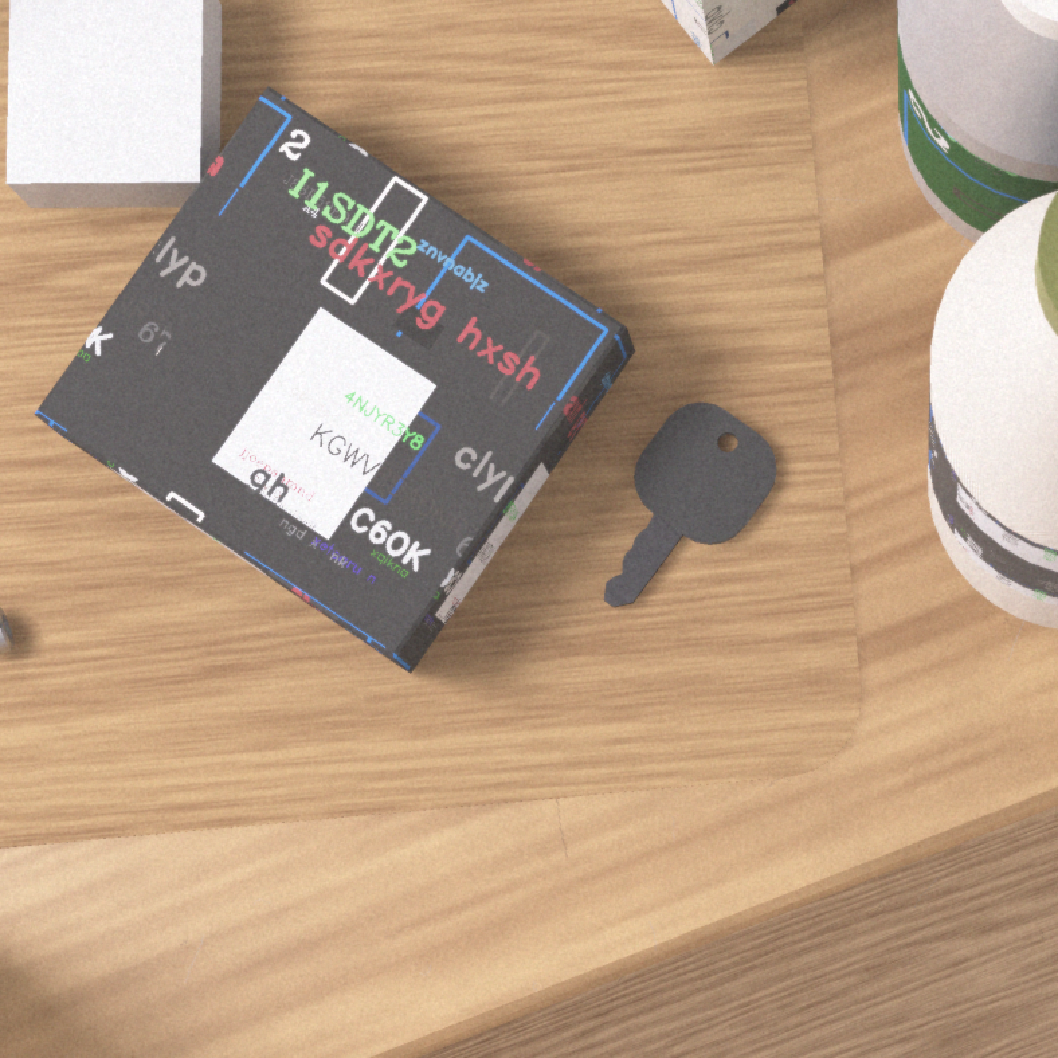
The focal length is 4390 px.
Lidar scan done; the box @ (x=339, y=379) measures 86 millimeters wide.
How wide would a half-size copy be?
43 millimeters.
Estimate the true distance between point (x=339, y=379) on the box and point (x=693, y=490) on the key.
73 millimeters.
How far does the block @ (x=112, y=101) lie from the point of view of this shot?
842 millimeters.
